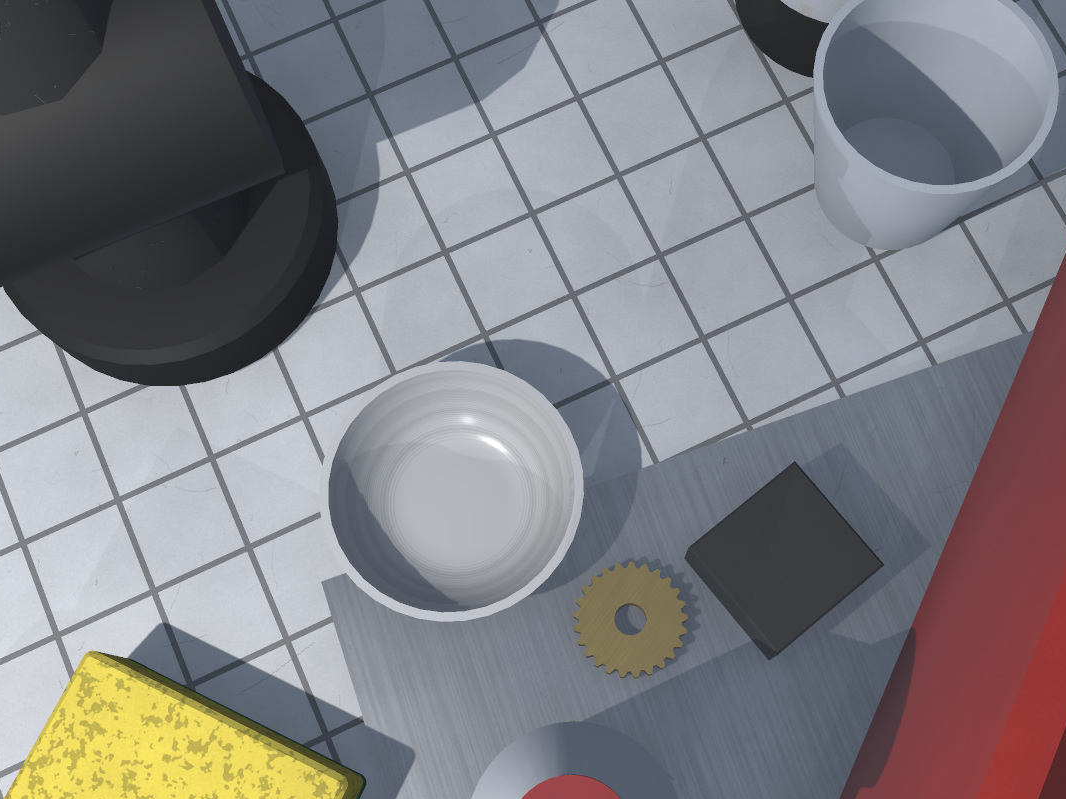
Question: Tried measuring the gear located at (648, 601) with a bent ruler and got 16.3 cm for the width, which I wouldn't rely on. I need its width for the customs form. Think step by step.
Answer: Depth ≈ 46.2 cm
Opposite edges: (591, 581), (669, 659)
Size in the image = √((669 − 591)² + (659 − 581)²) = 110 px
Focal length ≈ 1380 px
True size = depth × size in the image / focal length = 46.2 × 110 / 1380 = 3.7 cm
